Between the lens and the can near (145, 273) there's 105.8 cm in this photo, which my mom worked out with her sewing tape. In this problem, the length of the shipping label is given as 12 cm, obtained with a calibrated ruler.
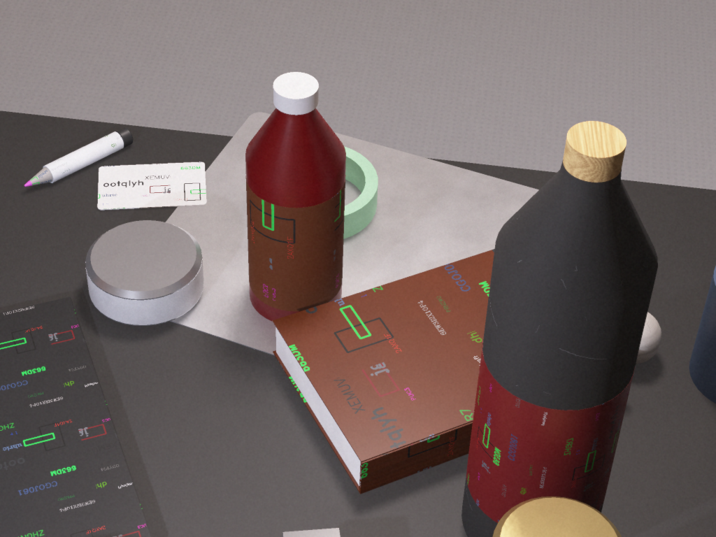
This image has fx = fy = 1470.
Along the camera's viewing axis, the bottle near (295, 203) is 99.3 cm out.
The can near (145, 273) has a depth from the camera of 105.8 cm.
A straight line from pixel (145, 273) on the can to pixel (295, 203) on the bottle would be 13.7 cm long.
